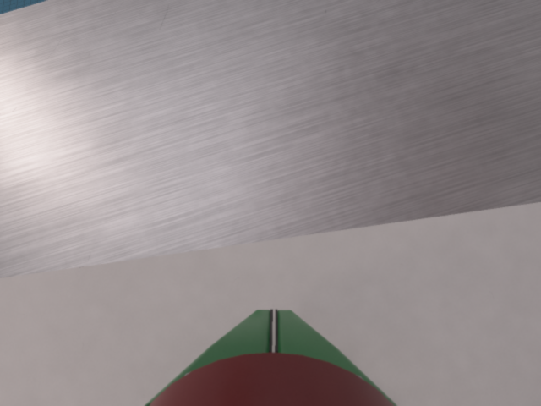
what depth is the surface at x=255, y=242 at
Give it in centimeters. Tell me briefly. 18.1cm or so.
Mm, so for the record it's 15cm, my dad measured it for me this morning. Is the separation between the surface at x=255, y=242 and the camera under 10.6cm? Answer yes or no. No
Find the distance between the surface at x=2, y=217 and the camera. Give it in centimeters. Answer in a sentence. The depth is 17.3cm.
